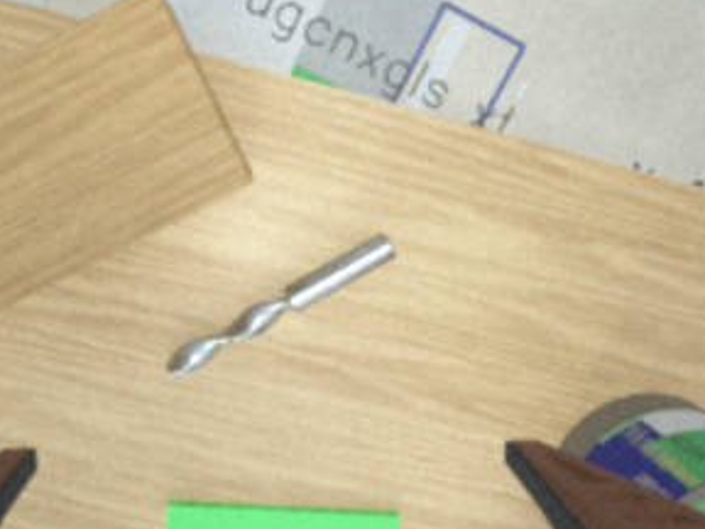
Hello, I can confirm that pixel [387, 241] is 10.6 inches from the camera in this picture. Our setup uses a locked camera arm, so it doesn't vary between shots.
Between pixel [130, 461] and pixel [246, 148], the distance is 5.5 inches.
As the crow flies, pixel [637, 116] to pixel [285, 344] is 6.4 inches.
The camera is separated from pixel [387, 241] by 10.6 inches.
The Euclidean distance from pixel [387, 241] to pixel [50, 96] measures 5.2 inches.
